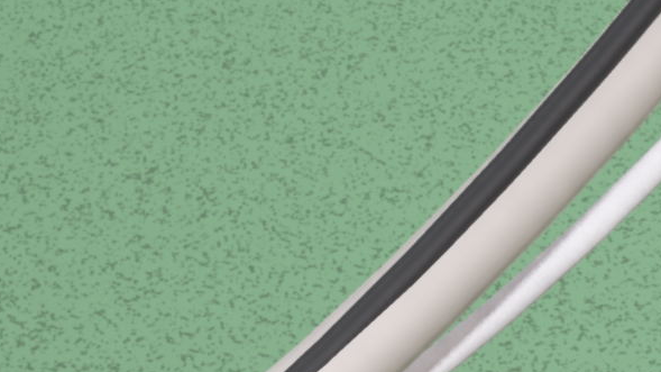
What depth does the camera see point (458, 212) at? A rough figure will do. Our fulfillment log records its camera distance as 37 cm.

37 cm

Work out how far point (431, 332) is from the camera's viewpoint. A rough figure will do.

37 cm

